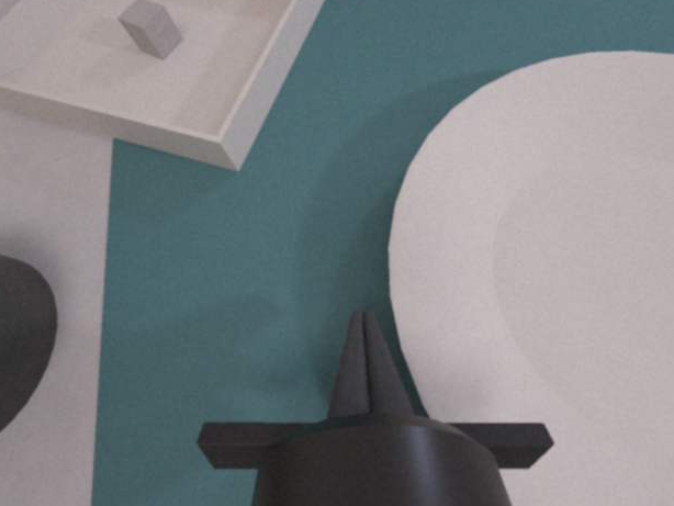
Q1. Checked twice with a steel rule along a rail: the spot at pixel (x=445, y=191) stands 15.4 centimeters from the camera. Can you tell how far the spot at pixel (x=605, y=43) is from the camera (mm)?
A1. 199 mm

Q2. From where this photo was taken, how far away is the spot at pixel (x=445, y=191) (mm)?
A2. 154 mm

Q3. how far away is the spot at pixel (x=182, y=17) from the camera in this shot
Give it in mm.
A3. 230 mm

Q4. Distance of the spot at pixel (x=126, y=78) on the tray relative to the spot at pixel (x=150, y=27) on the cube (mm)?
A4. 40 mm

